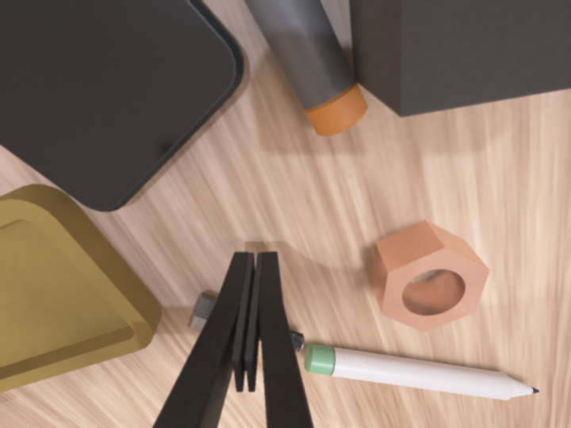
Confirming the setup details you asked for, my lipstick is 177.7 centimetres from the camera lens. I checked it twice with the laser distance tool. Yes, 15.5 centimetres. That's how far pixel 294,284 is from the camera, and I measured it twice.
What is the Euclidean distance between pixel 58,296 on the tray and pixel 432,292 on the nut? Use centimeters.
16.9
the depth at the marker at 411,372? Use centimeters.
17
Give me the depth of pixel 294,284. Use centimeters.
15.5
